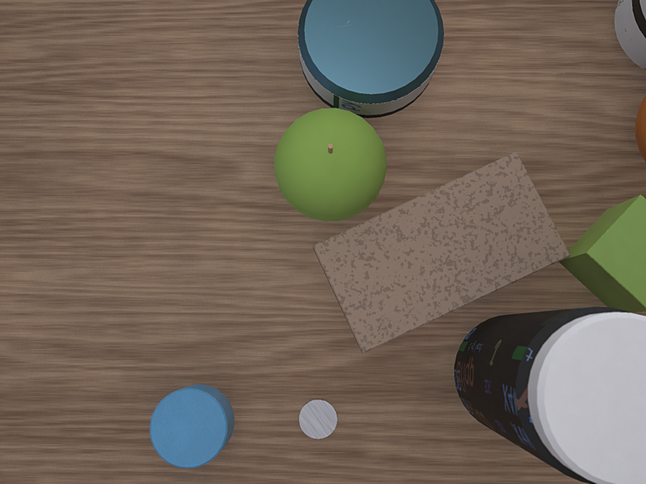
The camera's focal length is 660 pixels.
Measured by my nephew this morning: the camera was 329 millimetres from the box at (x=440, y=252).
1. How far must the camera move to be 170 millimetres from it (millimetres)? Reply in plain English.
Going by the figure you gave, it's 159 millimetres.
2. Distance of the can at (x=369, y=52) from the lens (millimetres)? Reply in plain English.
The z-distance from the camera to the can at (x=369, y=52) is 330 millimetres.
